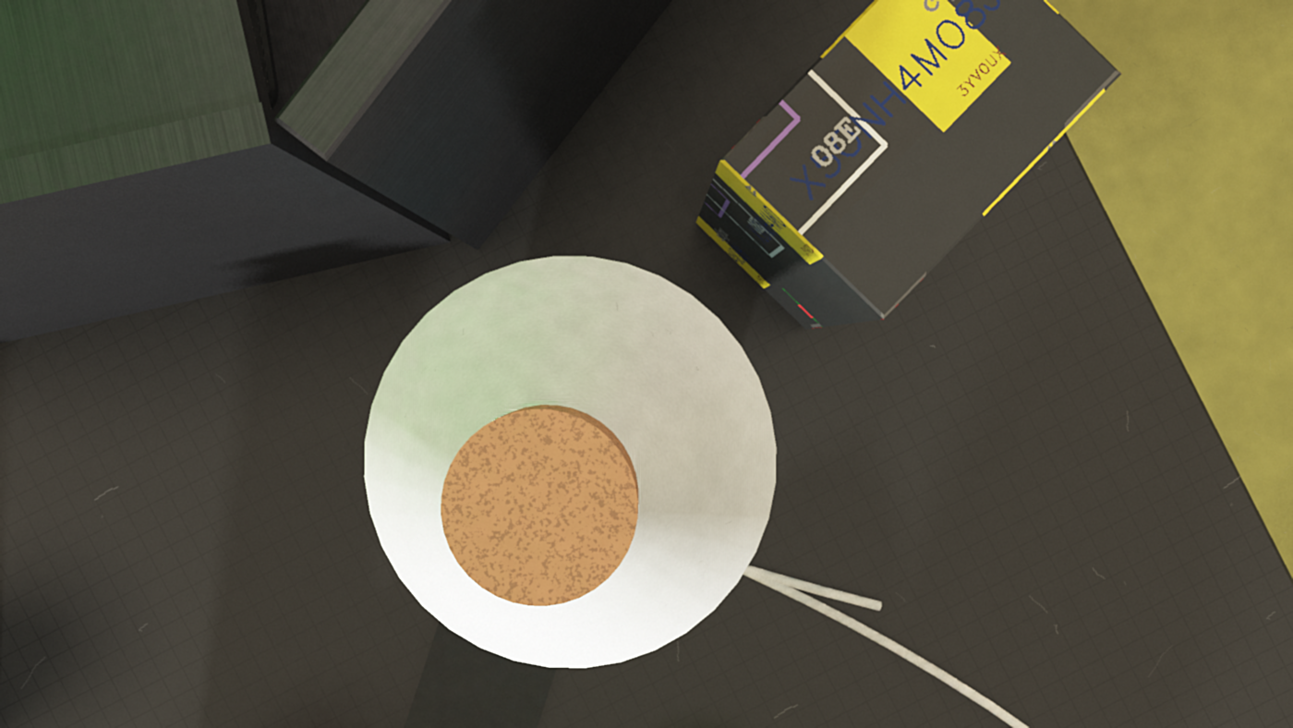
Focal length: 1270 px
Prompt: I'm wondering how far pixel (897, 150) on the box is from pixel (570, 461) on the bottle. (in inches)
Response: 7

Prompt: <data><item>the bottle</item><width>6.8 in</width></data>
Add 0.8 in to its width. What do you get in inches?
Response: 7.6

